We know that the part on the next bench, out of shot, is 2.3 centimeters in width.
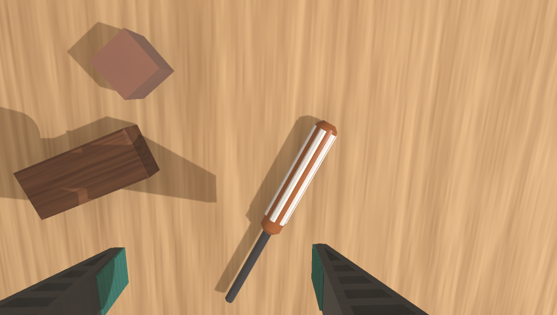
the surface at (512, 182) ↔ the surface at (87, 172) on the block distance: 26.7 centimeters
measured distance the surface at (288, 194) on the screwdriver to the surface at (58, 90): 15.2 centimeters
